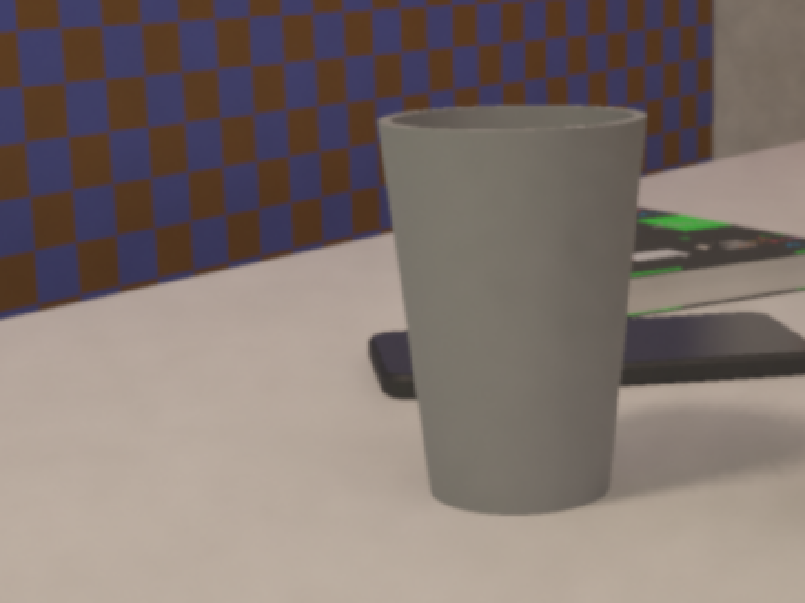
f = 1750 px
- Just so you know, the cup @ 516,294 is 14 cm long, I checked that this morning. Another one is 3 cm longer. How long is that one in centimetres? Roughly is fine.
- 17 cm
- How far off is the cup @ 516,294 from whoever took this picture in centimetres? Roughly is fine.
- 53 cm
